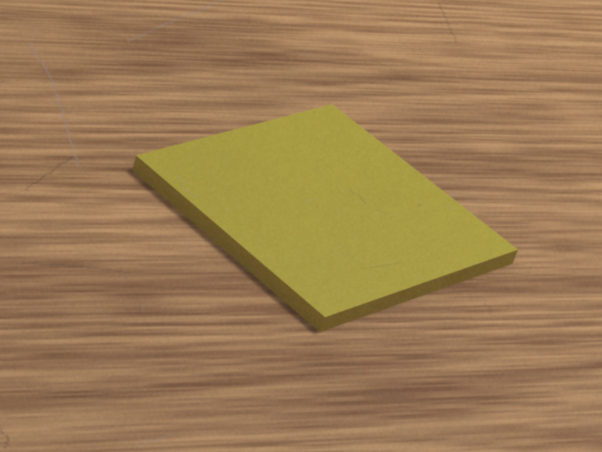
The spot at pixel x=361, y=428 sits 50.4cm from the camera.
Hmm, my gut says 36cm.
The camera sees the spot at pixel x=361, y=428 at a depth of 50.4cm.
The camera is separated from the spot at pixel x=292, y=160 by 58cm.
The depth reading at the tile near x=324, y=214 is 56.3cm.
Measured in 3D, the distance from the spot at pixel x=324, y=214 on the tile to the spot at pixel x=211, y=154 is 3.3cm.
